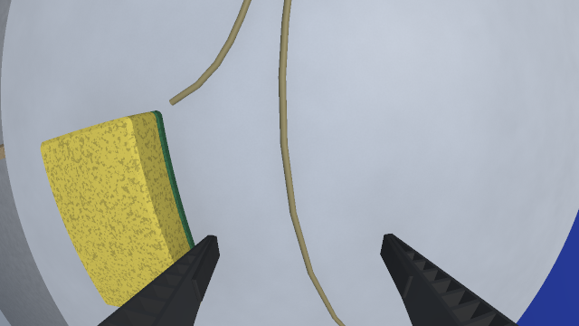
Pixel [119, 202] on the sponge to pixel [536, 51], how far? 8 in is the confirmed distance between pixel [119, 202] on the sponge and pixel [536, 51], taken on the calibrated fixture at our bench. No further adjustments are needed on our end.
Between pixel [119, 202] on the sponge and pixel [536, 51], the distance is 8 in.

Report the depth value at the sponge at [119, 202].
The camera depth at the sponge at [119, 202] is 3 in.

